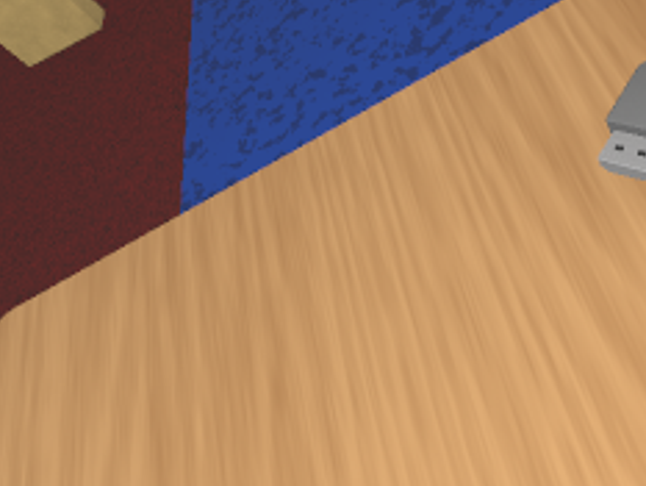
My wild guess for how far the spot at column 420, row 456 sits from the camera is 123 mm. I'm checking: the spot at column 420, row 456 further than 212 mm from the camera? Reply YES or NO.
NO
